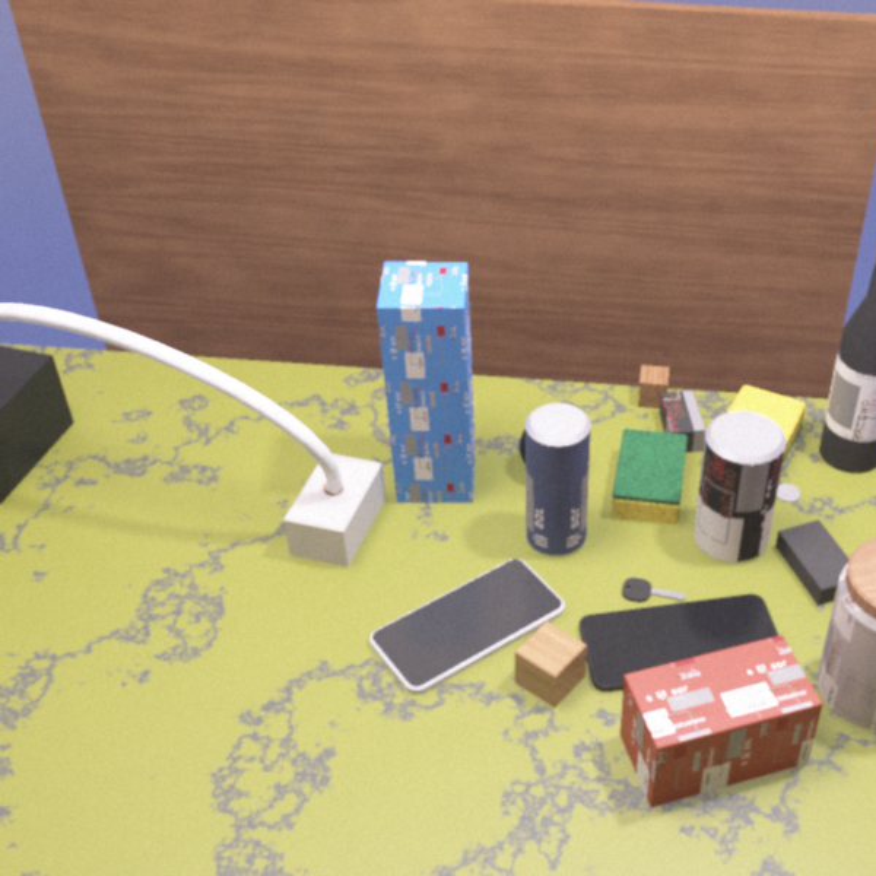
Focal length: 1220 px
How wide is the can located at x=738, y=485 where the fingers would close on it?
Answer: Around 65 millimetres.
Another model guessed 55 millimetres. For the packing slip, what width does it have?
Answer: Around 65 millimetres.
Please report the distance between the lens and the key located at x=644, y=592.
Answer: Around 1020 millimetres.
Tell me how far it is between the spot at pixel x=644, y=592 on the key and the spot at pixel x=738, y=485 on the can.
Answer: Around 121 millimetres.
